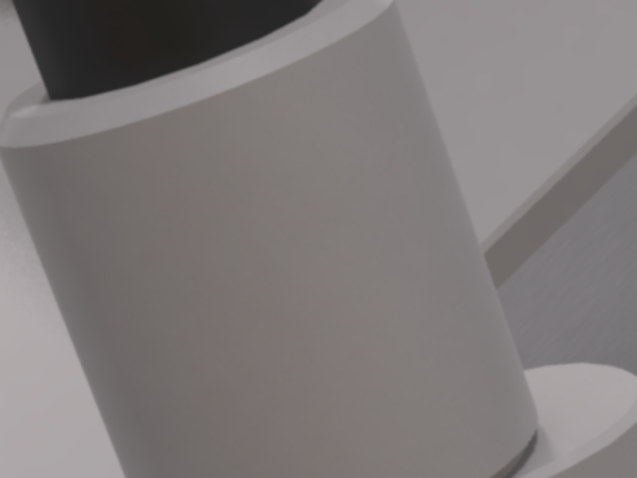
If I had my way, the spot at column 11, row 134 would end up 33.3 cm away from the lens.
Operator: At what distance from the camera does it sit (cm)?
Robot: approx. 37.4 cm
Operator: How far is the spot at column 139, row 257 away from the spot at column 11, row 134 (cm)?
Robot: approx. 2.6 cm
